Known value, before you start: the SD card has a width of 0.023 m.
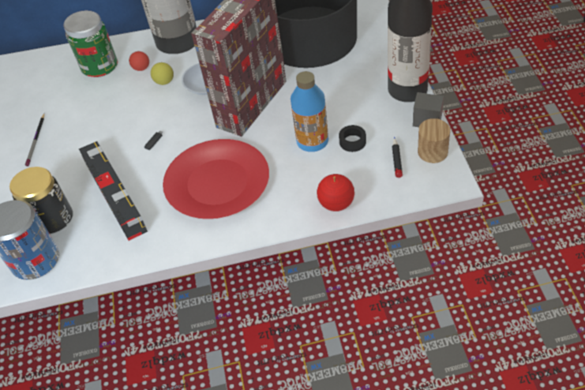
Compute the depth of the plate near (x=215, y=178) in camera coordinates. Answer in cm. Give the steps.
True span ≈ 17.5 cm
Edges: (163, 179), (268, 179)
Apparent span = 268 − 163 = 105 px
Focal length ≈ 720 px
Depth = focal length × true span ÷ apparent span = 720 × 17.5 ÷ 105 = 120.0 cm
